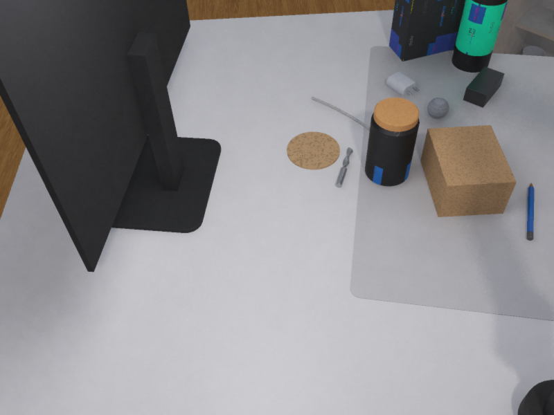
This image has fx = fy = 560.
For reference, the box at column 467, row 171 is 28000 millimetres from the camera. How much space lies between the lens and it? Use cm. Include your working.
28000 millimetres can't be right, so I'll go by the picture.
Physical span ≈ 13.7 cm
Opposite edges: (424, 173), (509, 168)
Span in the image = √((509 − 424)² + (173 − 168)²) = 85 px
Depth = focal length × physical span ÷ span in the image = 560 × 13.7 ÷ 85 = 90.3 cm
